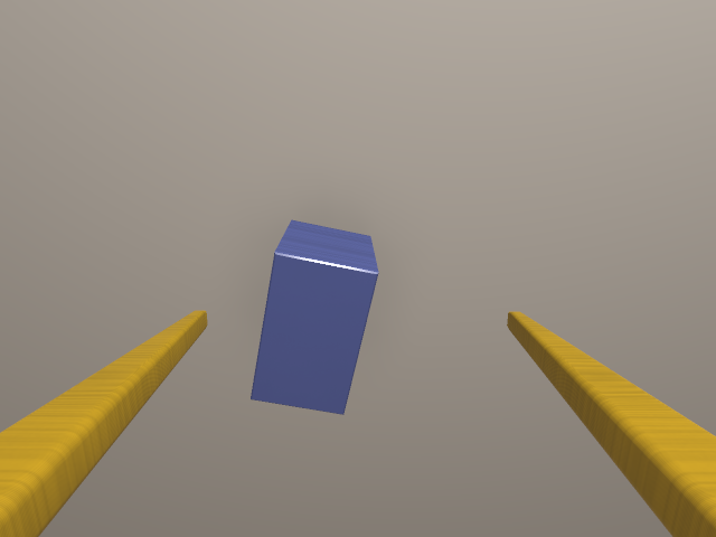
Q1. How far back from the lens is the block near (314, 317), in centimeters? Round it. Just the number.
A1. 19

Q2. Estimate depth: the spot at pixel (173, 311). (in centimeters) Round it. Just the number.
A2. 25

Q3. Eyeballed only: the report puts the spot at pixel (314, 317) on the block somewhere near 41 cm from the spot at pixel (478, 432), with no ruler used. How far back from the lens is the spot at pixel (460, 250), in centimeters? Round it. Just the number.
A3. 24

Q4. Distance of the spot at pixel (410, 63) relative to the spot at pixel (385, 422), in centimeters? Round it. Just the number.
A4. 21

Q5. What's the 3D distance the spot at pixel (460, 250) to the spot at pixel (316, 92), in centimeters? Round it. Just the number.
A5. 11

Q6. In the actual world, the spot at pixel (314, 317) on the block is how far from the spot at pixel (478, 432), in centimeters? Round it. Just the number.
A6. 16

